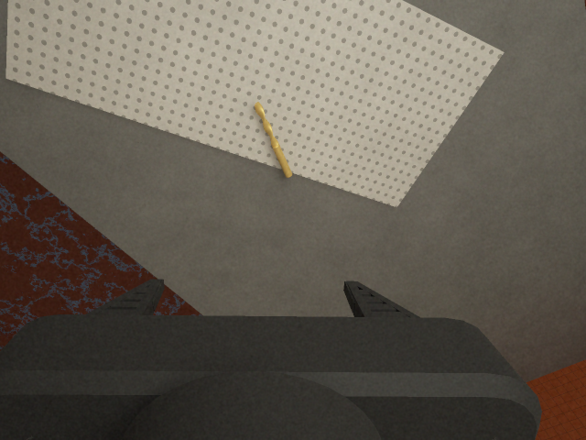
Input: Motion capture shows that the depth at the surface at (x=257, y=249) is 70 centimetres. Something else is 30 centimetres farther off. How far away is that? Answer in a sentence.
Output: It works out to 100 centimetres.
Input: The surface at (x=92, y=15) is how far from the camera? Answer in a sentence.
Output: The depth is 44.7 centimetres.
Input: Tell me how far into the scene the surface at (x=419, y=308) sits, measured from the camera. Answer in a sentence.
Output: The depth is 86.2 centimetres.
